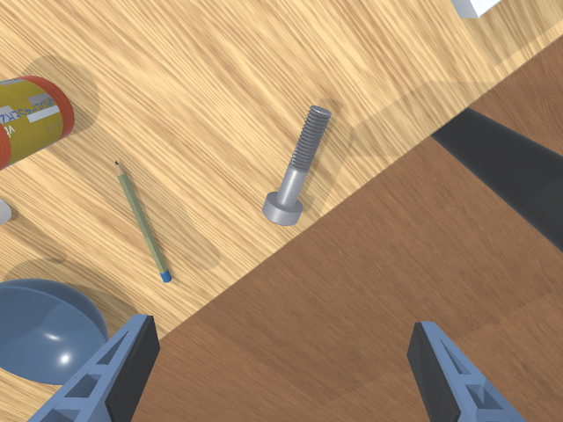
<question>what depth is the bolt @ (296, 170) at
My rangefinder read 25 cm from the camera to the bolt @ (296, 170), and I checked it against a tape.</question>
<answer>25 cm</answer>
